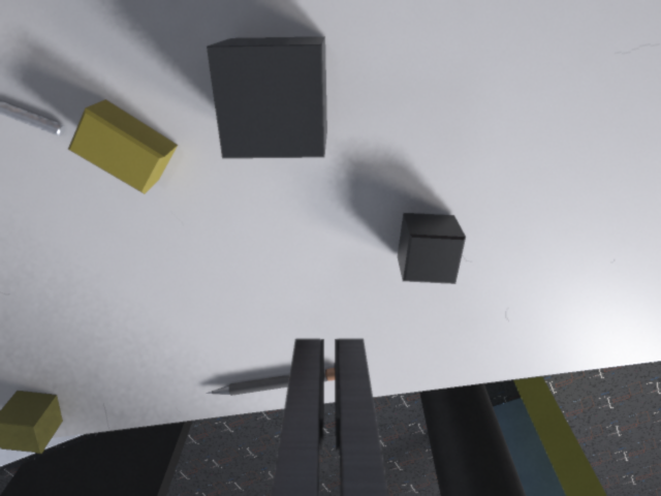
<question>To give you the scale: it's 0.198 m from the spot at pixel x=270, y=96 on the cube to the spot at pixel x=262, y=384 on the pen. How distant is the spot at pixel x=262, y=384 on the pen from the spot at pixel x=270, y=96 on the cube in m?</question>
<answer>0.198 m</answer>
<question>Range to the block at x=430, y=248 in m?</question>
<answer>0.223 m</answer>
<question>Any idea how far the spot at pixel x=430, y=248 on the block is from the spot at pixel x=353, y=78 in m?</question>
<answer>0.09 m</answer>
